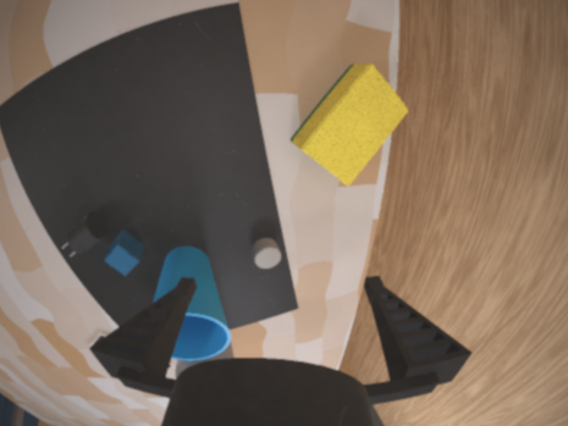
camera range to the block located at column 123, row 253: 21.9 cm
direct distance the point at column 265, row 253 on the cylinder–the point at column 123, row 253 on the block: 15.1 cm
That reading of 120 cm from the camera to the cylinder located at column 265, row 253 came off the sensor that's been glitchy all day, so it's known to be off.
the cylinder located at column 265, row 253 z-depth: 27.9 cm
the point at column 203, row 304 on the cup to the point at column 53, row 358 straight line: 44.4 cm
